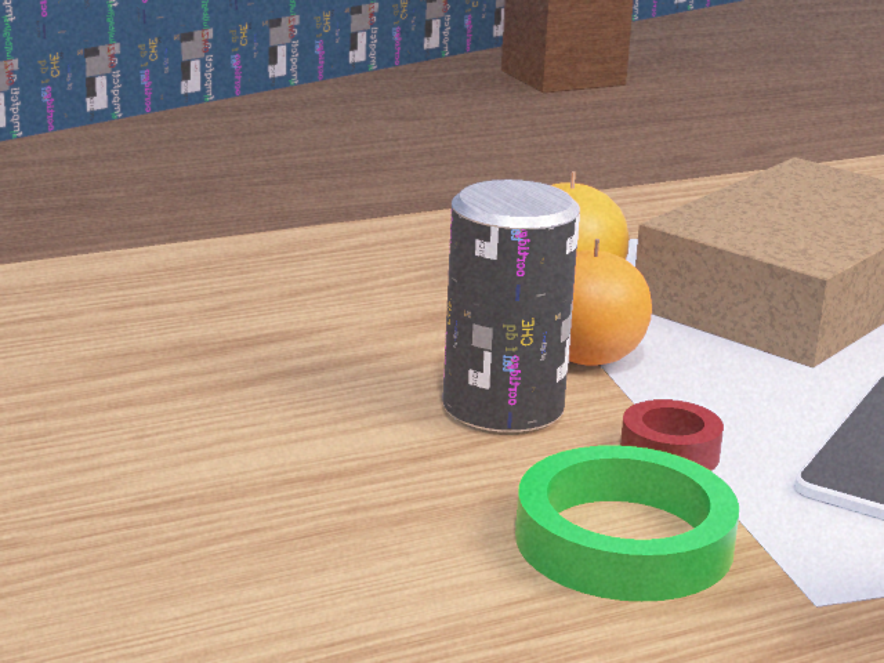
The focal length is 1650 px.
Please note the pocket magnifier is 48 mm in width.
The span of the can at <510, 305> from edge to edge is 64 mm.
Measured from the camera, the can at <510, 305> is 838 mm away.
